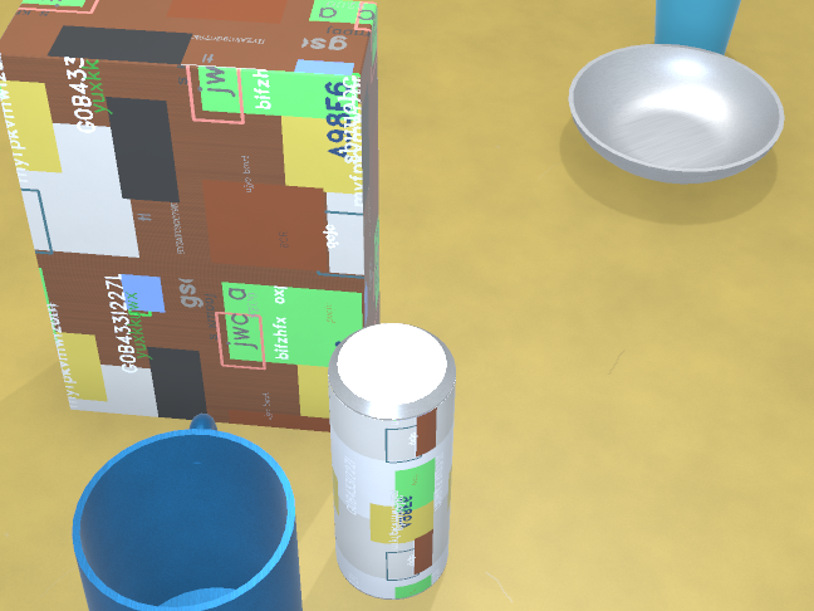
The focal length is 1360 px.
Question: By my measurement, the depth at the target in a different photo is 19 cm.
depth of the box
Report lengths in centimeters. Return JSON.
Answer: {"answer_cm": 60.8}

